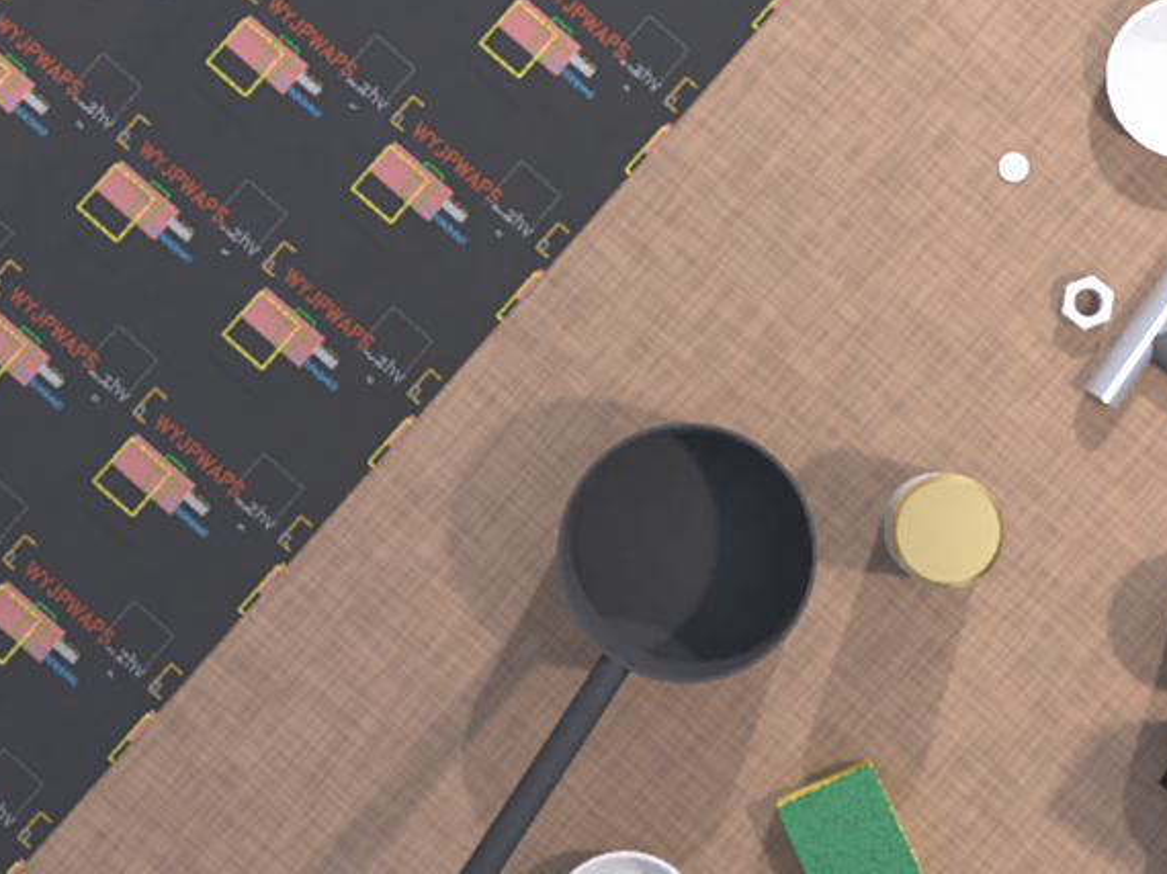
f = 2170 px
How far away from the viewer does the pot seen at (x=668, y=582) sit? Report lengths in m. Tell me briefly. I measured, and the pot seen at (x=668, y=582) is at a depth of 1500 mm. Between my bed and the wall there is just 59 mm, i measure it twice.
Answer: That's 1.5 m.
